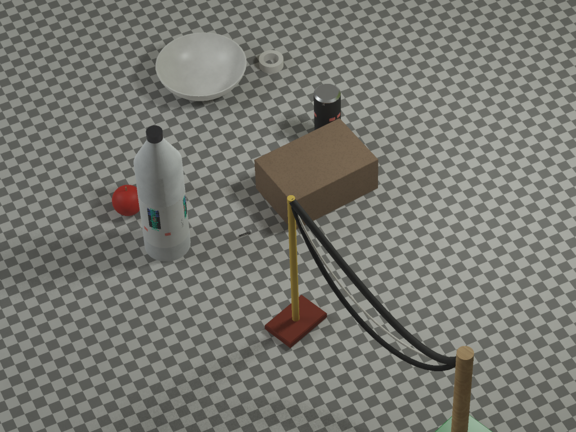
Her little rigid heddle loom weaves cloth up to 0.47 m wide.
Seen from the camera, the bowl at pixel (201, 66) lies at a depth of 3.82 m.
